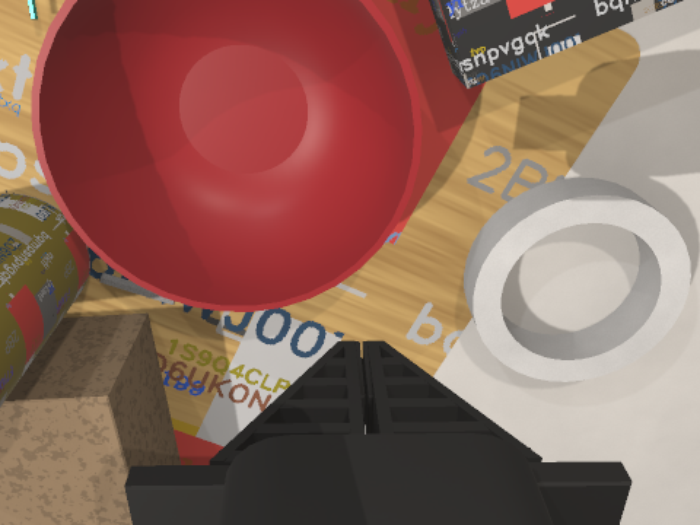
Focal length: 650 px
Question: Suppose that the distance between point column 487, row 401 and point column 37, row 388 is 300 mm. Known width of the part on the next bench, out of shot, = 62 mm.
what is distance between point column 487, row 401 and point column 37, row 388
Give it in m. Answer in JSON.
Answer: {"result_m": 0.3}

